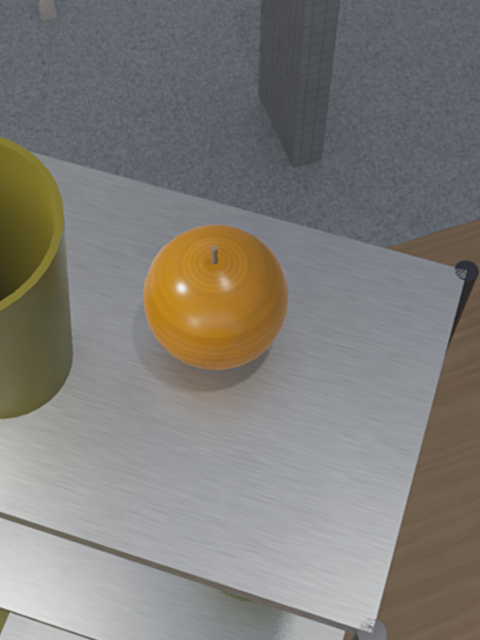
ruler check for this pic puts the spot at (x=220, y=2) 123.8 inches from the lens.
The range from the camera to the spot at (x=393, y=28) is 121.8 inches.
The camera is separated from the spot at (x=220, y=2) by 123.8 inches.
